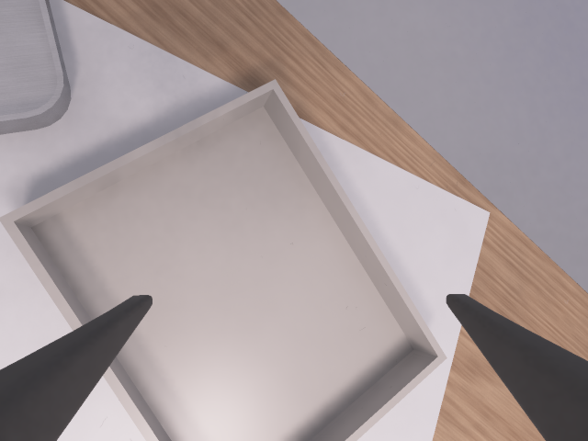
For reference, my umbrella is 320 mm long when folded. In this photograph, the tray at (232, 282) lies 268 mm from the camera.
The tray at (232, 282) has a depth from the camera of 268 mm.
